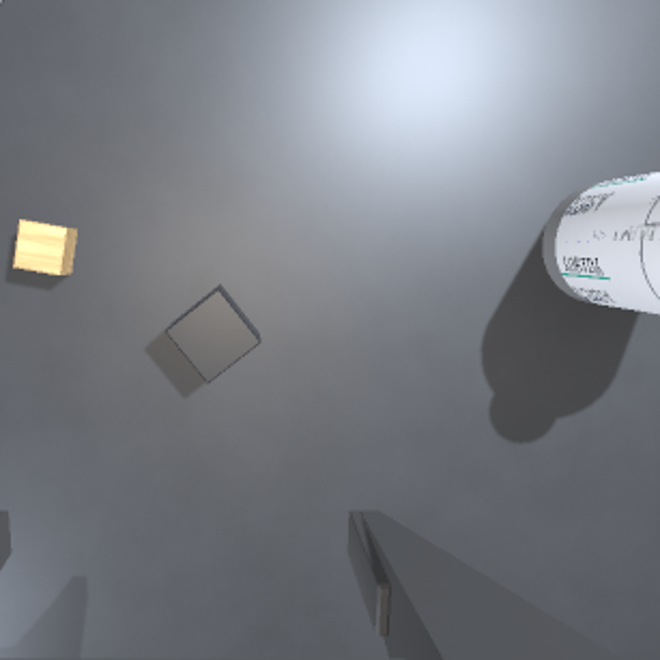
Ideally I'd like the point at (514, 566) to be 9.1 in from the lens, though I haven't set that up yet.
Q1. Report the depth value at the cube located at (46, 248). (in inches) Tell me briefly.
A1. 12.3 in.

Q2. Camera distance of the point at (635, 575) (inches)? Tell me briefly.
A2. 16.2 in.

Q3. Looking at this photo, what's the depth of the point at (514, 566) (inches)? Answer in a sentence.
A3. The depth is 15.8 in.

